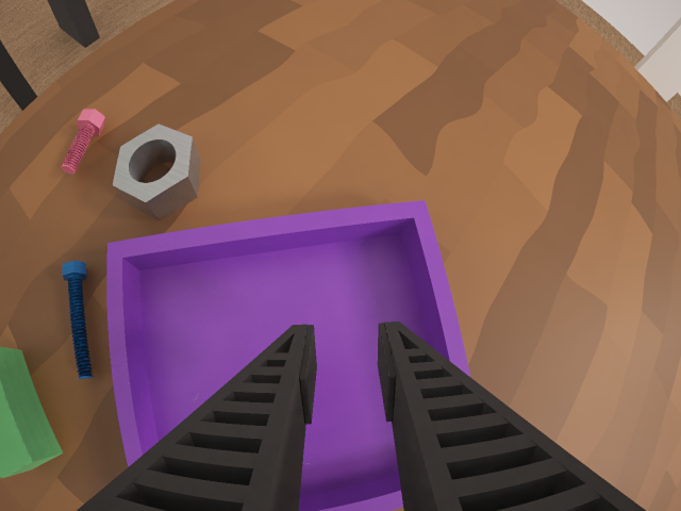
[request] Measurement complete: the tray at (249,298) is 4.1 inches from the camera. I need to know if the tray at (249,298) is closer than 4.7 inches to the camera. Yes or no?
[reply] yes
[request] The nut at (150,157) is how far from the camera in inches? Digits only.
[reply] 4.3
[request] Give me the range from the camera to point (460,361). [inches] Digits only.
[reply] 3.7
